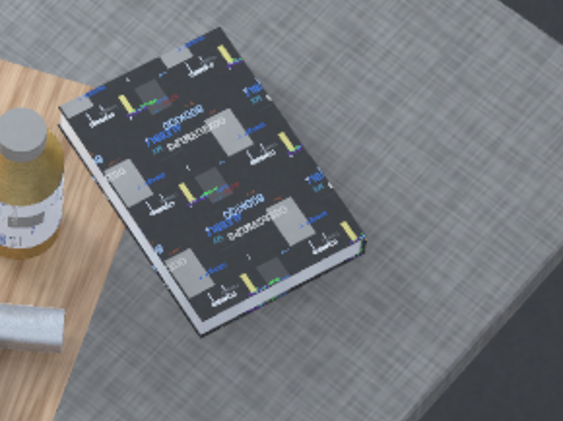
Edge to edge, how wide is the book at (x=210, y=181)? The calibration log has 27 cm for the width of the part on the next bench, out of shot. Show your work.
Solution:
Distance ≈ 263.6 cm
Edges: (132, 233), (290, 127)
Size in pixels = √((290 - 132)² + (233 - 127)²) = 190 px
Focal length ≈ 4310 px
Physical size = distance · size in pixels / focal length = 263.6 · 190 / 4310 = 11.6 cm
